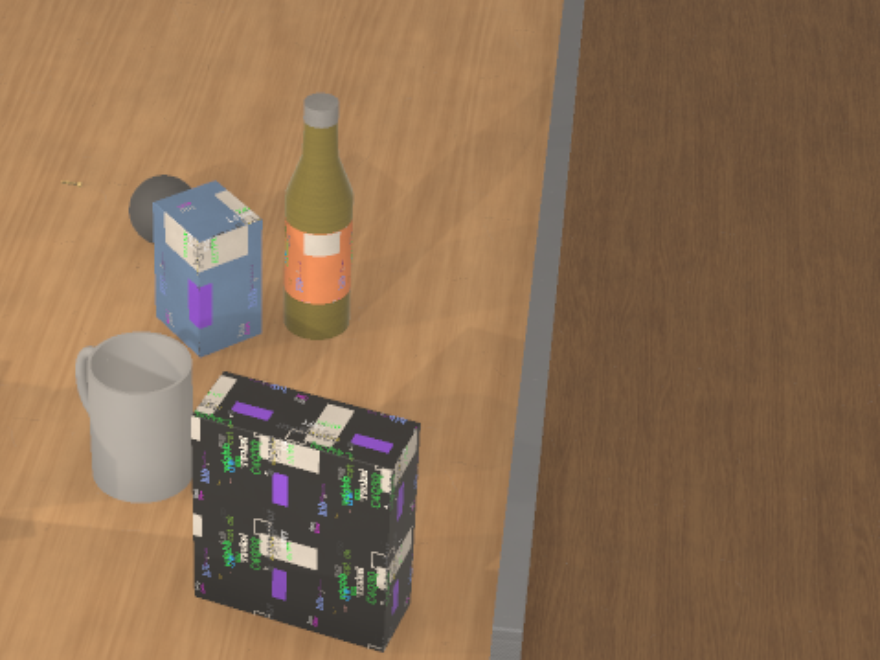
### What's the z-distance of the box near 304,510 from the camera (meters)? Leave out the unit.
1.73

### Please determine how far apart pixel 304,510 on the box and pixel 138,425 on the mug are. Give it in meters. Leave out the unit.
0.2

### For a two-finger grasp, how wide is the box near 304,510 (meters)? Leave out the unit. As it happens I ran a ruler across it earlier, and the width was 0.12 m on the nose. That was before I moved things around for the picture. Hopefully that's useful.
0.12

